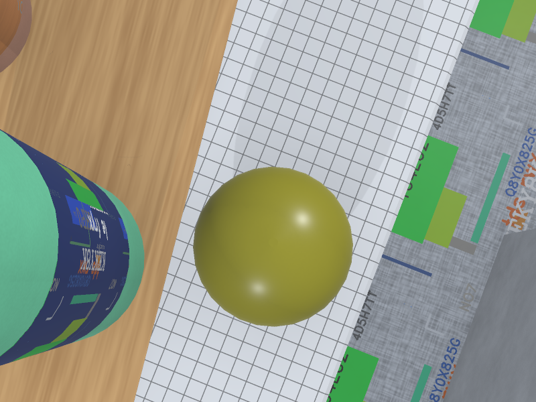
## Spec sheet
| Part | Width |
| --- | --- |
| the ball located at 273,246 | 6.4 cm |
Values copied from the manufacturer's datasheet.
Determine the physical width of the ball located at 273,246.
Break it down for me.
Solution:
Real size = 6.4 cm (as stated)
No estimate is needed, so the answer is 6.4 cm.
